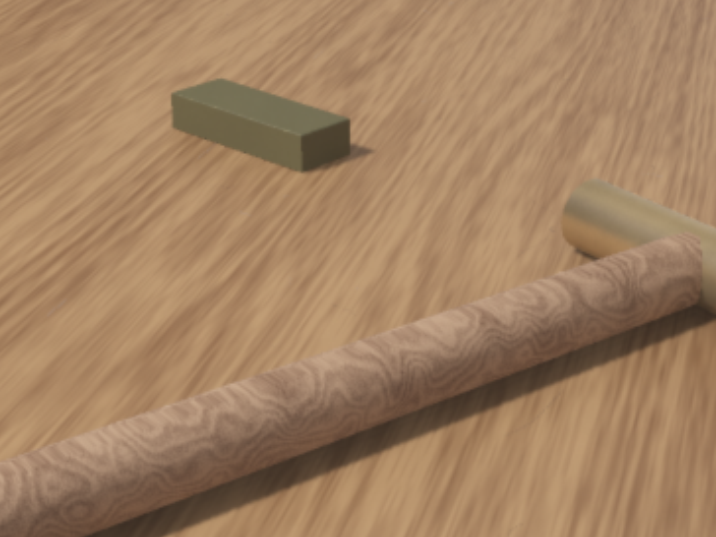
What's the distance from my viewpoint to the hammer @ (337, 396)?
432 mm
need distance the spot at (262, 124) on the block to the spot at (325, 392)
238 mm
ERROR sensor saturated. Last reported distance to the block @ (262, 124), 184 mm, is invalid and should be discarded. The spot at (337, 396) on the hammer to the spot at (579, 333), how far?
93 mm
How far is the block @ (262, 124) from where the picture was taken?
647 mm
